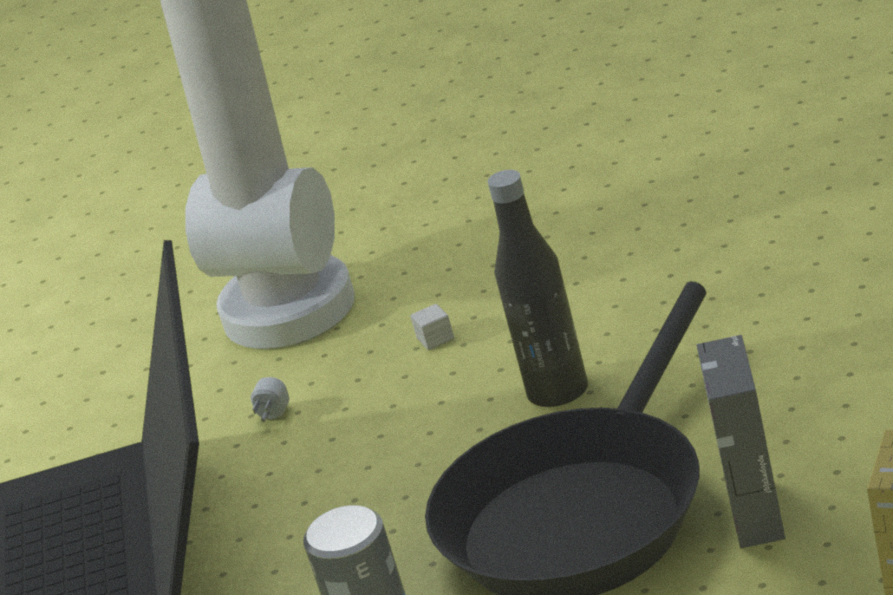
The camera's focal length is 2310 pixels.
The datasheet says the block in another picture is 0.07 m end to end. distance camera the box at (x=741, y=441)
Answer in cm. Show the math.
Physical size ~ 17.4 cm
Opposite edges: (720, 339), (763, 543)
Size in pixels = sqrt((763 - 720)**2 + (543 - 339)**2) = 208 px
Distance = focal length * physical size / size in pixels = 2310 * 17.4 / 208 = 193.2 cm
